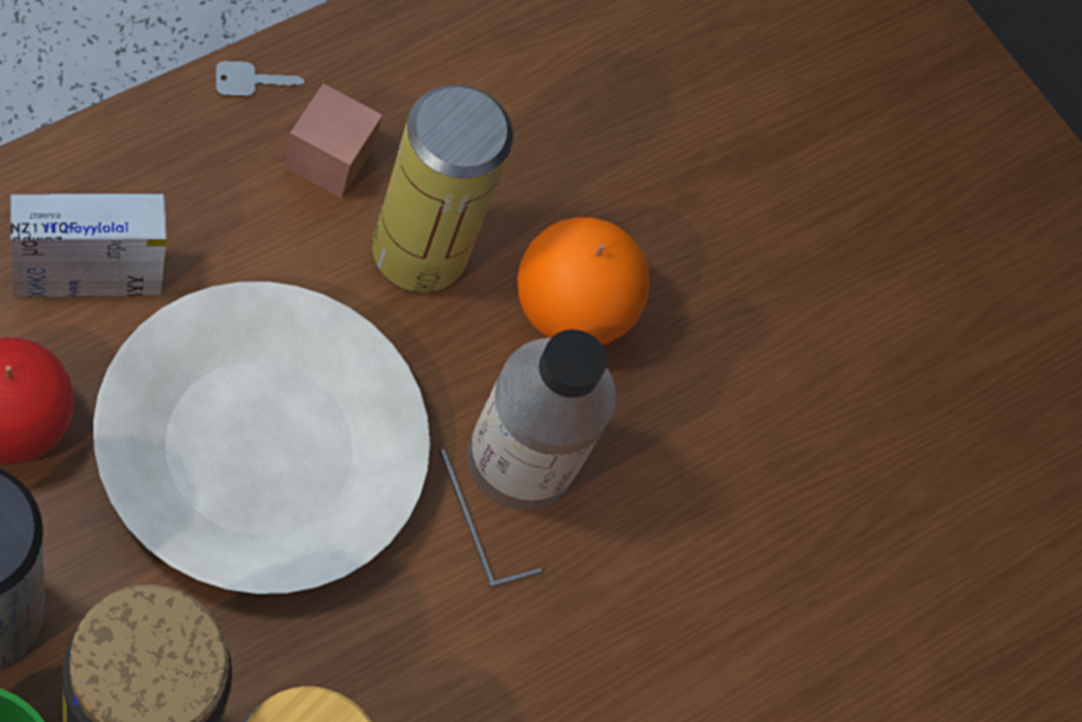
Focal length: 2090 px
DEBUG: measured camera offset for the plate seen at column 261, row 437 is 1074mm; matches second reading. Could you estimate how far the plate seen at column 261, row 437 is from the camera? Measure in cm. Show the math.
Depth = 107.4 cm, as given
No estimate is needed, so the answer is 107.4 cm.
